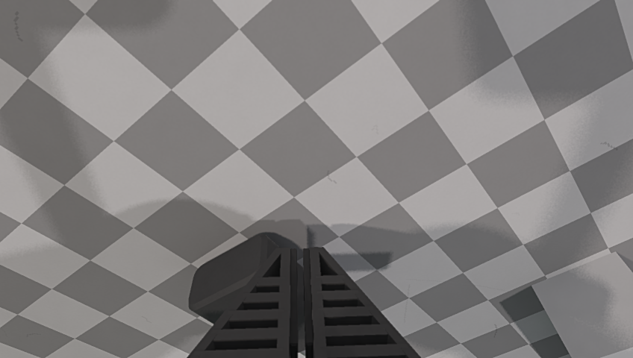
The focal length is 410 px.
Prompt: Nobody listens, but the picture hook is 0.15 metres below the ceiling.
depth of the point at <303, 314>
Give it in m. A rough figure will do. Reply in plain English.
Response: The z-distance from the camera to the point at <303, 314> is 0.14 metres.

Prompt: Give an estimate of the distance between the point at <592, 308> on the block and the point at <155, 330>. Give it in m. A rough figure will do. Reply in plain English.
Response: Taking depth into account, the point at <592, 308> on the block and the point at <155, 330> are 0.17 metres apart.

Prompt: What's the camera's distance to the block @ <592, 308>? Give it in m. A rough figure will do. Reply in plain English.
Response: The camera sees the block @ <592, 308> at a depth of 0.15 metres.

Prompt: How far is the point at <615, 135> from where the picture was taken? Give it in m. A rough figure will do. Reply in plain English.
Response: Along the camera's viewing axis, the point at <615, 135> is 0.12 metres out.

